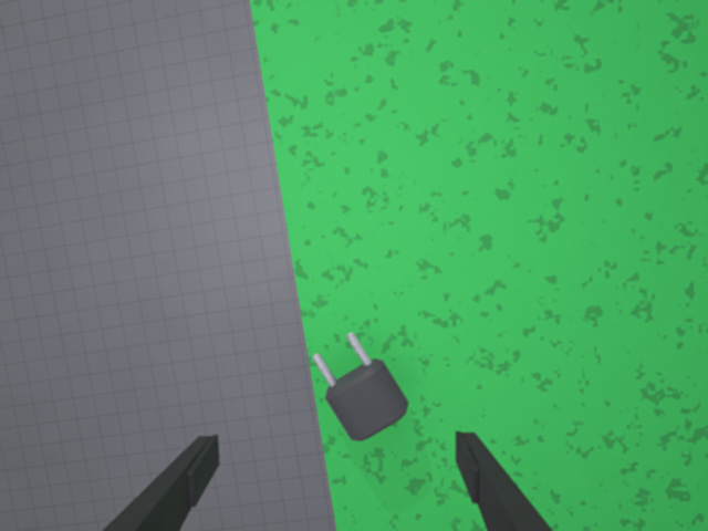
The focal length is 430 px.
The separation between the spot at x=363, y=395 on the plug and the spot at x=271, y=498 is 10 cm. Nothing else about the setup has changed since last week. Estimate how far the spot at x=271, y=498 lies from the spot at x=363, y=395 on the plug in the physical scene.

10 cm

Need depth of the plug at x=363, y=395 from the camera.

approx. 23.7 cm

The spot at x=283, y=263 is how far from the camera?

approx. 26.2 cm

